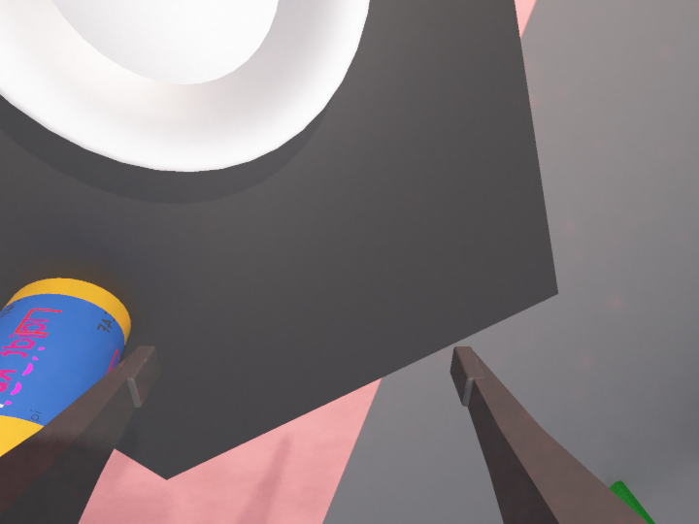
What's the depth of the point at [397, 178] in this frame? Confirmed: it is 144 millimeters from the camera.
144 millimeters.

